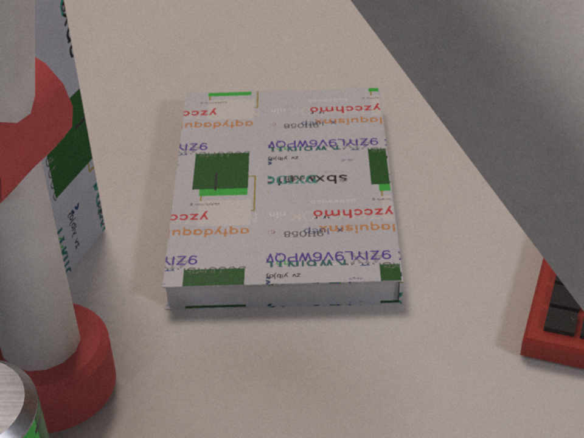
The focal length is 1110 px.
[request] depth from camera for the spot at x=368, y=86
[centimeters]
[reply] 80.3 cm.
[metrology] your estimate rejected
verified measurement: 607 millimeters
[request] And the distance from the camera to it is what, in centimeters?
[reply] 60.7 cm.
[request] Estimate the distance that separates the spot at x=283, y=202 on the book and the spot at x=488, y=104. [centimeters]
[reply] 36.6 cm.
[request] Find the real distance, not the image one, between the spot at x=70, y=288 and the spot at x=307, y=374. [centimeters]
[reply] 11.7 cm.
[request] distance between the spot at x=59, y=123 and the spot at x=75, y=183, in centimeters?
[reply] 11.9 cm.
